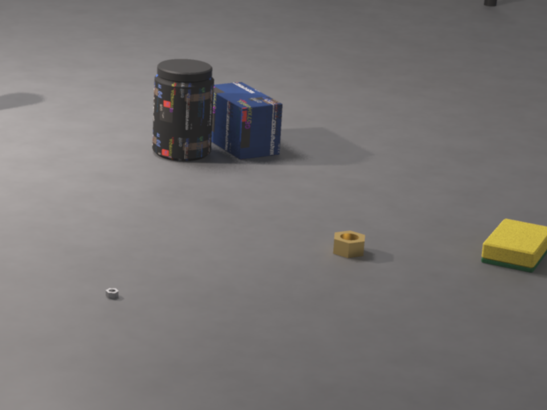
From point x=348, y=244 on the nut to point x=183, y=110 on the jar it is 0.41 m.
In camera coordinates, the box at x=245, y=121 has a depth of 2.21 m.
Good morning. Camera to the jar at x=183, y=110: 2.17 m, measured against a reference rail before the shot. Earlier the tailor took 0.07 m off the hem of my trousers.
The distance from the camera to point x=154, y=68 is 2.68 m.
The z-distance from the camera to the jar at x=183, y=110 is 2.17 m.
